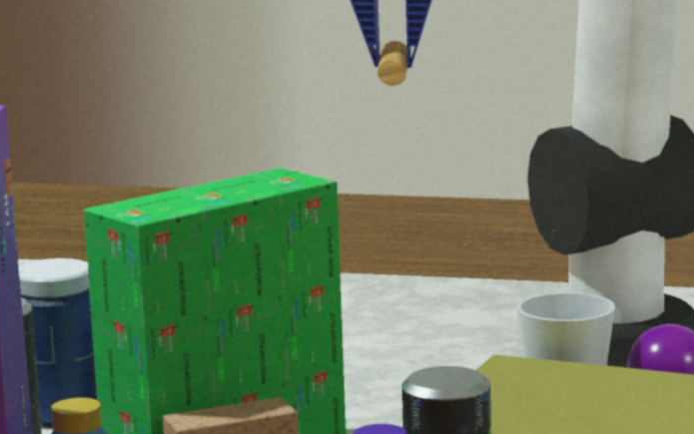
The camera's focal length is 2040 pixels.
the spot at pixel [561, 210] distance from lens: 5.3 ft.
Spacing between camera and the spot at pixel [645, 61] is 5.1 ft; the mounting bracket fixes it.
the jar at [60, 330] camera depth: 4.9 ft.
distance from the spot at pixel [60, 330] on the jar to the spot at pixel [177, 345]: 0.6 ft.
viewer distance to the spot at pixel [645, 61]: 5.1 ft.
